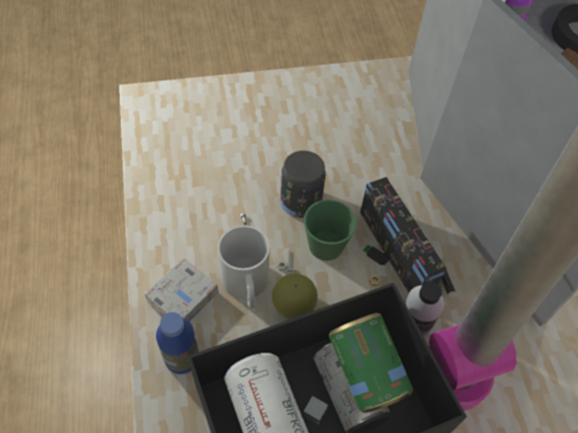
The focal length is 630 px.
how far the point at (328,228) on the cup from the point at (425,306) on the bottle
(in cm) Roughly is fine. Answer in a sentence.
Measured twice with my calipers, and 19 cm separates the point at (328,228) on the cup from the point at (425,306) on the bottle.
The 3D distance between the point at (328,228) on the cup and the point at (425,306) on the bottle comes to 19 cm.
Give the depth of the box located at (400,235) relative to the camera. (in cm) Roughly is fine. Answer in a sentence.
The z-distance from the camera to the box located at (400,235) is 78 cm.
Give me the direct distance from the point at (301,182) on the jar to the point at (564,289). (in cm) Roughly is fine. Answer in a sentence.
A straight line from the point at (301,182) on the jar to the point at (564,289) would be 34 cm long.
